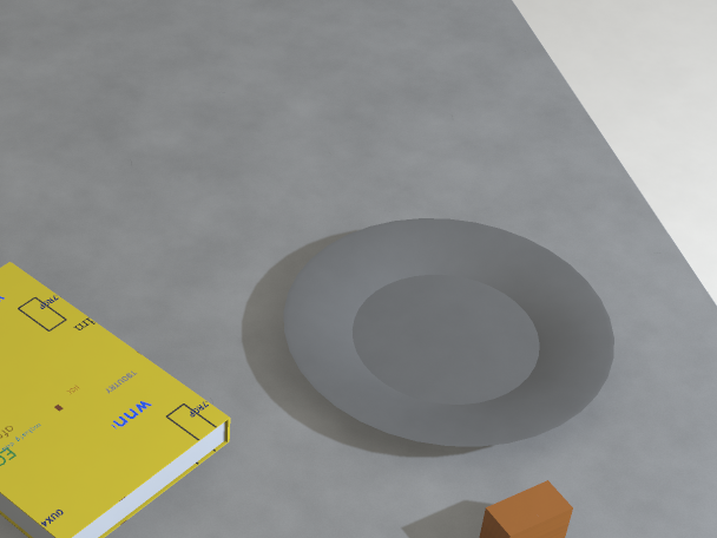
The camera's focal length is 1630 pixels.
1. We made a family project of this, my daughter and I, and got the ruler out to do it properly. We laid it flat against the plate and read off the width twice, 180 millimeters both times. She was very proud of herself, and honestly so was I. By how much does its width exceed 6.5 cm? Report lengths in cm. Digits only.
11.5
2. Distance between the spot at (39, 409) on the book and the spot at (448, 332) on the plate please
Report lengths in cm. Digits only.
23.5
